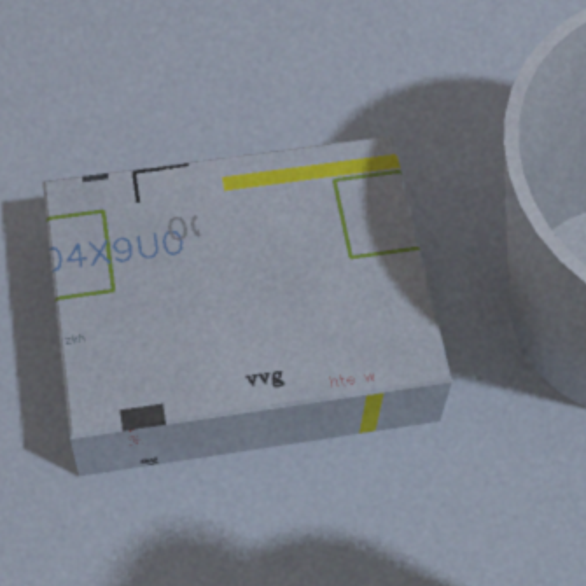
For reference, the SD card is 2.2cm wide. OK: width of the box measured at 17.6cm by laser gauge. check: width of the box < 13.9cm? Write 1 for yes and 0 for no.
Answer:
0
